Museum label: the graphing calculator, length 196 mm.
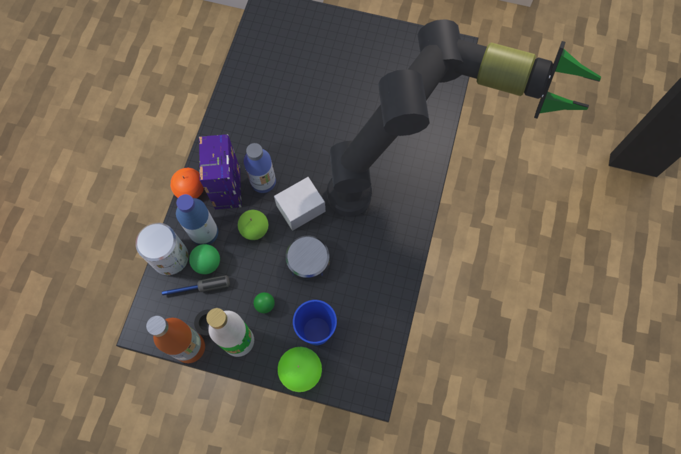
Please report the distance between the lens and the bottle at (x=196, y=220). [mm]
1153 mm
